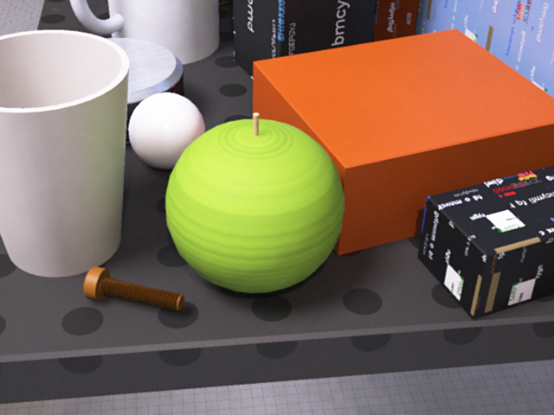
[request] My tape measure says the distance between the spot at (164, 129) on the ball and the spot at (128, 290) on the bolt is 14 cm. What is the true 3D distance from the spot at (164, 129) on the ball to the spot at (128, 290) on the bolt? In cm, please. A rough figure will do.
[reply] 14 cm
